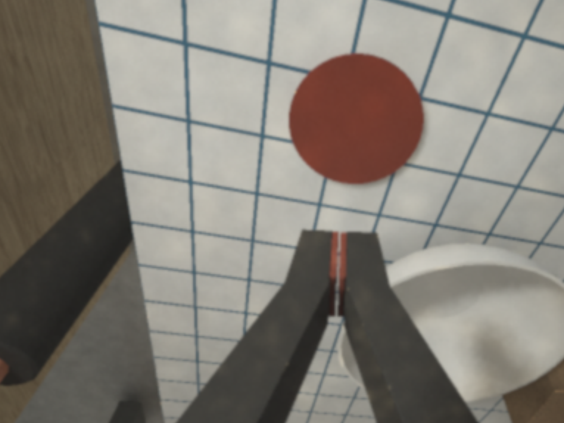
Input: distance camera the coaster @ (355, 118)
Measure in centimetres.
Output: 22.8cm
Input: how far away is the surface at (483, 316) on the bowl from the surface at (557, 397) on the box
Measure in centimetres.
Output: 9.7cm
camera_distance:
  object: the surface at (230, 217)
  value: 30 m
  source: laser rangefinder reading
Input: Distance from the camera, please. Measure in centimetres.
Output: That 30 m doesn't fit this picture. I'd estimate 29.6cm.
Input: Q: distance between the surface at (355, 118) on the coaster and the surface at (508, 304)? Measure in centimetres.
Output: 22.7cm
